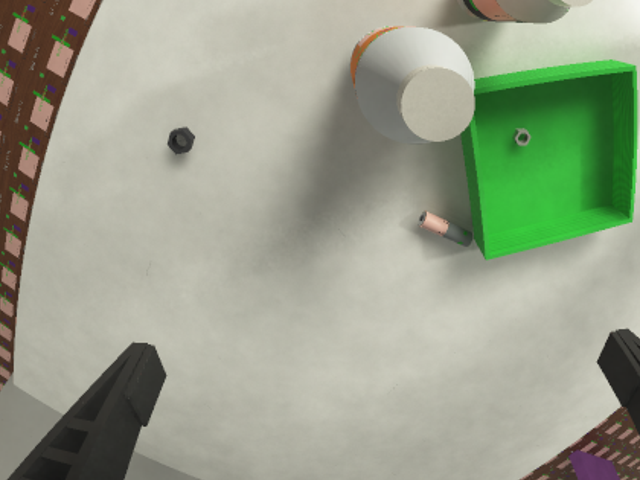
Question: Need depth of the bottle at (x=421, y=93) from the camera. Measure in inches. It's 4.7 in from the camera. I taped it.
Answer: 4.7 in

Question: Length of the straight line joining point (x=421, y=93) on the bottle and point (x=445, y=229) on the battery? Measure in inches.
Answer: approx. 6.6 in

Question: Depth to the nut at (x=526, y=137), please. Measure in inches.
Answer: approx. 9.6 in

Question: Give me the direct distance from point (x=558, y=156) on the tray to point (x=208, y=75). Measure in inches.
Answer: approx. 9.4 in

